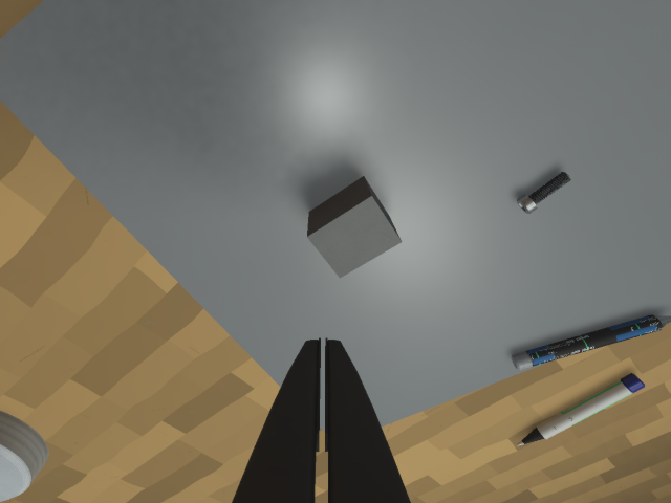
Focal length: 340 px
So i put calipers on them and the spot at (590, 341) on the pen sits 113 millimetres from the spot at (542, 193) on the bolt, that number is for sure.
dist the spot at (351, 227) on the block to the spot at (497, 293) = 112 millimetres
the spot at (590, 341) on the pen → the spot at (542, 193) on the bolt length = 113 millimetres
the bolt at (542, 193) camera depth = 164 millimetres
